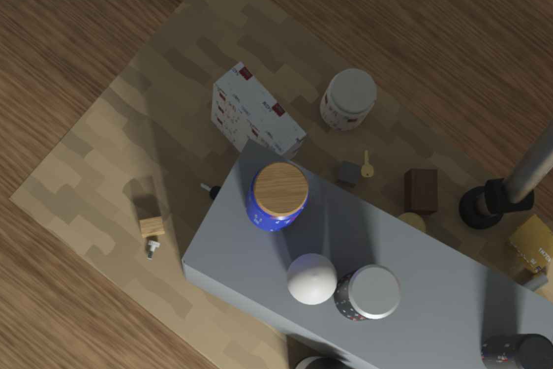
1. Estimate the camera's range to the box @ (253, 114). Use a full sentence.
The distance from the camera to the box @ (253, 114) is 132 cm.
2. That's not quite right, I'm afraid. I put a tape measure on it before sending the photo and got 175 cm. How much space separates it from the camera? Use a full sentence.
The depth at the box @ (253, 114) is 175 cm.
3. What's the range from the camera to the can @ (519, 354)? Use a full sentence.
The distance from the camera to the can @ (519, 354) is 139 cm.
